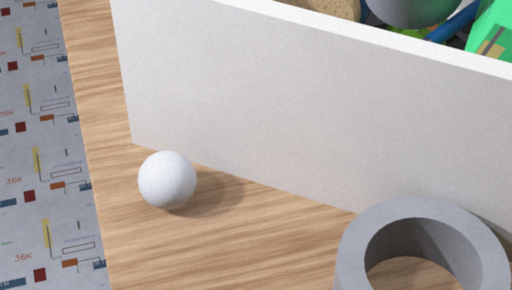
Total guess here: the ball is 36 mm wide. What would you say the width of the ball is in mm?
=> ~42 mm
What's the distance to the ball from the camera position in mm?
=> ~626 mm
